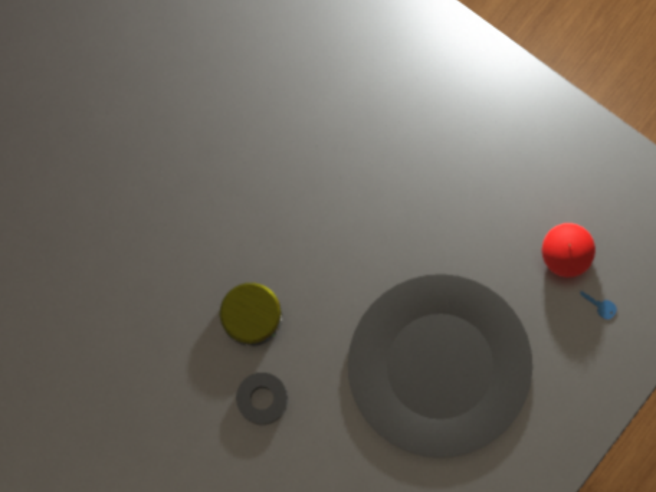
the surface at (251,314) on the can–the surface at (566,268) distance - 0.44 m
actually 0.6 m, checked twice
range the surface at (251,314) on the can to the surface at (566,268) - 0.6 m
